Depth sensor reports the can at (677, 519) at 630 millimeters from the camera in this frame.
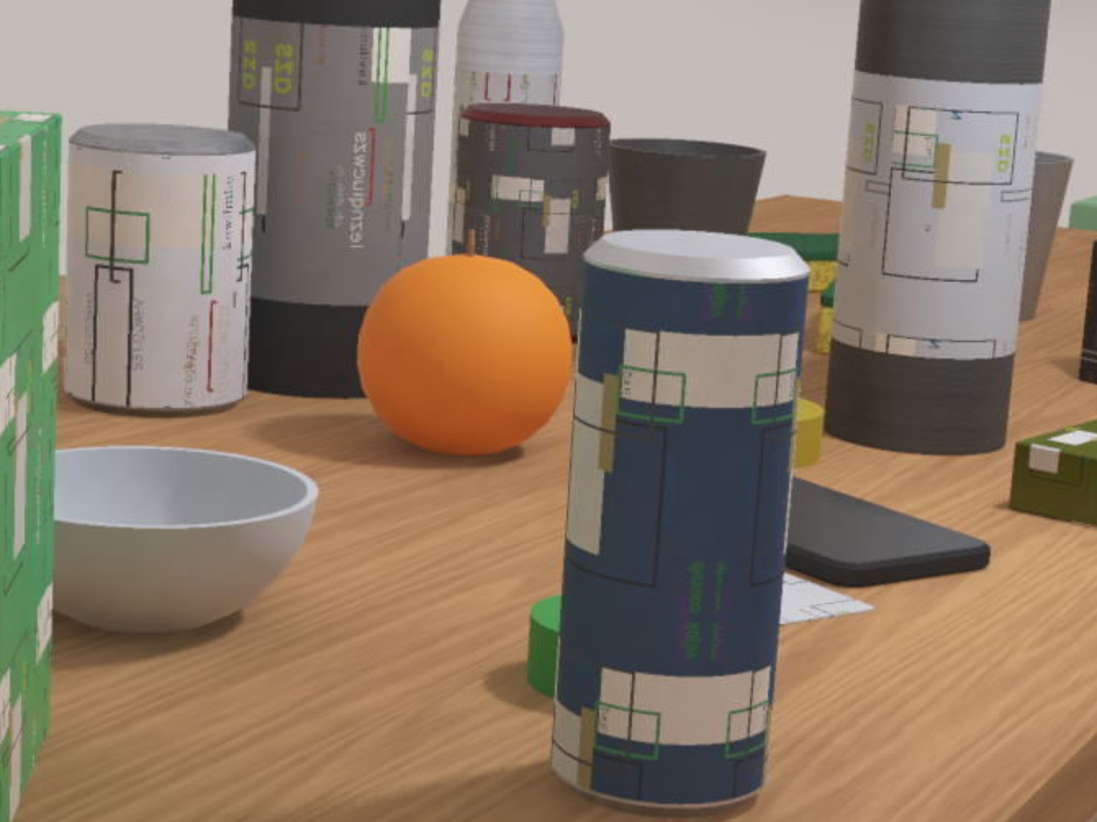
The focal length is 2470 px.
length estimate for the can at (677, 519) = 153 millimeters
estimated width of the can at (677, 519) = 58 millimeters
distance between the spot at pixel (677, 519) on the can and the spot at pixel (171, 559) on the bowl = 189 millimeters
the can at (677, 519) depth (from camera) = 630 millimeters
